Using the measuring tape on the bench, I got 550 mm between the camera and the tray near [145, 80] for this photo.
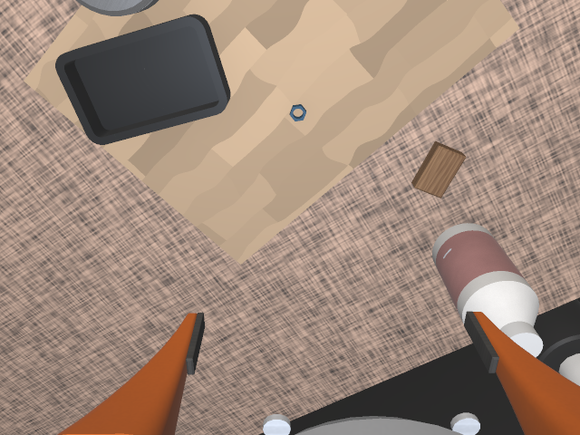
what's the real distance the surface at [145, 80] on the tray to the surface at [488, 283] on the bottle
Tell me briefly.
443 mm
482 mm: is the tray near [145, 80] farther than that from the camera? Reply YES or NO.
YES
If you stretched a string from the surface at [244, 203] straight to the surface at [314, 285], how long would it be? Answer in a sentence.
I get 160 mm.
